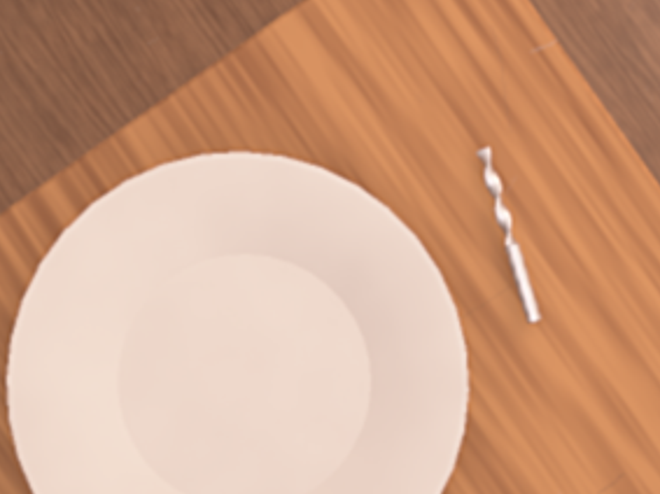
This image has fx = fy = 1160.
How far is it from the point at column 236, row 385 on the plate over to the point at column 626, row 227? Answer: Around 0.167 m
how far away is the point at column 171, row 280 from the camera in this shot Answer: Around 0.471 m
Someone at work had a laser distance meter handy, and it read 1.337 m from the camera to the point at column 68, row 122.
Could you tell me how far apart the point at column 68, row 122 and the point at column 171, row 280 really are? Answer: Around 0.908 m
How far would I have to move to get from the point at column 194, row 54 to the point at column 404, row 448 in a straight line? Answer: Around 0.938 m
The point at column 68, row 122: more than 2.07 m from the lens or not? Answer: No
